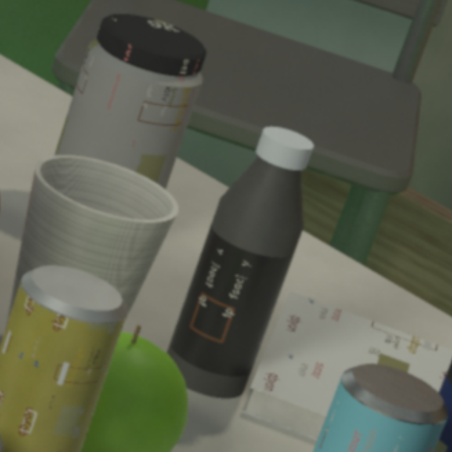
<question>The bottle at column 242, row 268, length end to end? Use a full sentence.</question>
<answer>The true length of the bottle at column 242, row 268, not its pixel size, is 16 cm.</answer>
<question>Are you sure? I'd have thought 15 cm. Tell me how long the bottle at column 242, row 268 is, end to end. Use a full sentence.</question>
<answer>The true length of the bottle at column 242, row 268, not its pixel size, is 16 cm.</answer>
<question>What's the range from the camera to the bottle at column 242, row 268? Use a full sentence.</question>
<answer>Measured from the camera, the bottle at column 242, row 268 is 137 cm away.</answer>
